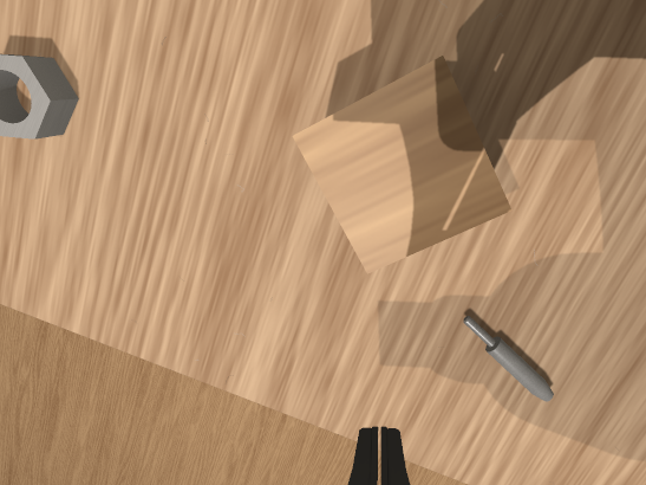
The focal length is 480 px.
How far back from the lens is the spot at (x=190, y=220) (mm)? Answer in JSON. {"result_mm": 227}
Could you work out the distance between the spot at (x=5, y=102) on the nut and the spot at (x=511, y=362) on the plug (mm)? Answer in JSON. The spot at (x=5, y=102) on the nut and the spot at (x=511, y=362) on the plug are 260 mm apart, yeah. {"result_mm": 260}
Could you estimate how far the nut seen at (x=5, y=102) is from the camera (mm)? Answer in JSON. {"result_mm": 229}
